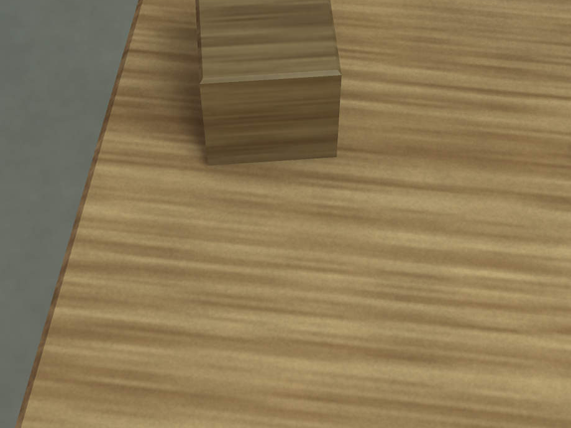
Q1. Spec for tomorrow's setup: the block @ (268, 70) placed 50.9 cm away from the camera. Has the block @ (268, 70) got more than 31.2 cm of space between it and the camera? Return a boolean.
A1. False

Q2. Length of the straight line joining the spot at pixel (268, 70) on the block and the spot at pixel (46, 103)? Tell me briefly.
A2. Estimated: 132 cm.

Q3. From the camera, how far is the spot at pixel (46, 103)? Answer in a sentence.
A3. Its depth is about 152.2 cm.

